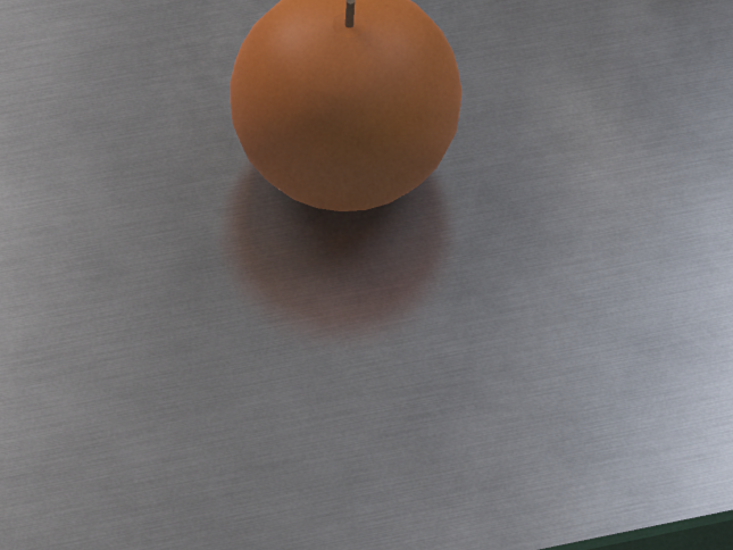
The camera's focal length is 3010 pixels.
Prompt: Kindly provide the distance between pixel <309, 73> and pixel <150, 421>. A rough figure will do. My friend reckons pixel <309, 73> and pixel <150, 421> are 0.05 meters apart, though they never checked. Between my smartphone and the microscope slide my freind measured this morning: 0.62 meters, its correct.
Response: Approximately 0.11 meters

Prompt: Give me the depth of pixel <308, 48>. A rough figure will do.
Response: Approximately 0.85 meters

